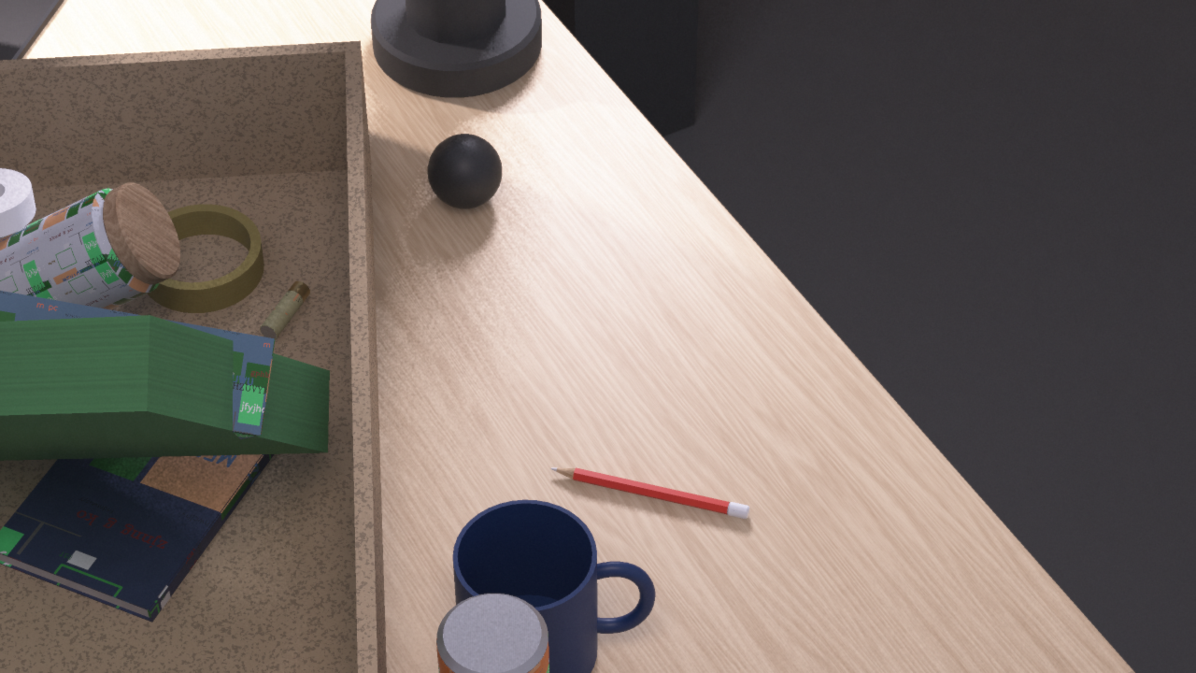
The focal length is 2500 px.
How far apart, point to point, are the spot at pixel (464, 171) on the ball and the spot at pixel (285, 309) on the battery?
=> about 17 cm
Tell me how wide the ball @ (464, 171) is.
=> about 5 cm
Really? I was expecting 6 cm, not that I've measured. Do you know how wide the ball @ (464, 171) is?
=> about 5 cm
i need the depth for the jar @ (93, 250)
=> about 171 cm
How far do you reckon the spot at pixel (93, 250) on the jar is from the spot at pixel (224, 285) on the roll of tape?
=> about 13 cm
